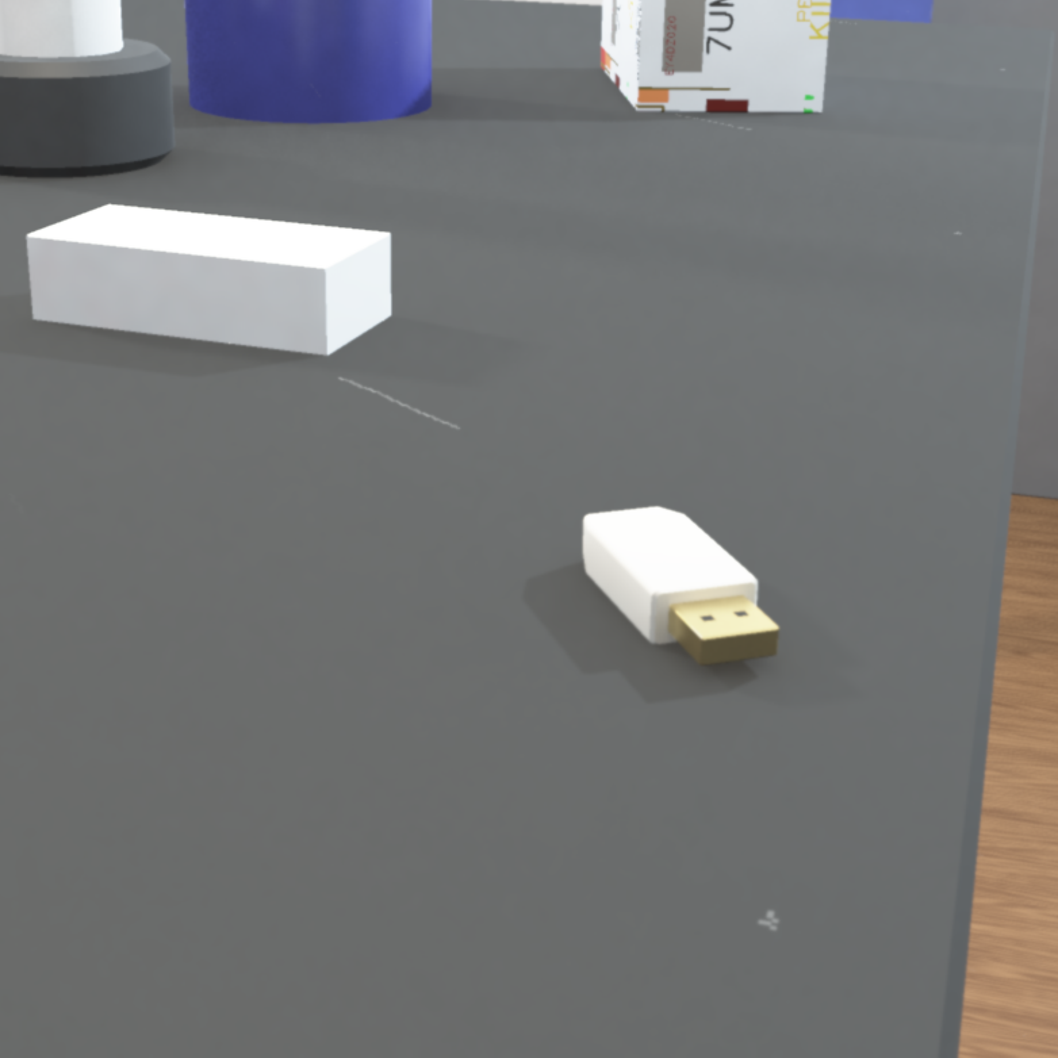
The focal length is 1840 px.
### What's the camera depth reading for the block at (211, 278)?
About 40.1cm.

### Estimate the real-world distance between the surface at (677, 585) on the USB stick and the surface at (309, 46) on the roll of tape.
About 44.3cm.

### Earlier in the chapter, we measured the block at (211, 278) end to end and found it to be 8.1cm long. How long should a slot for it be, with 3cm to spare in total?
11.1cm.

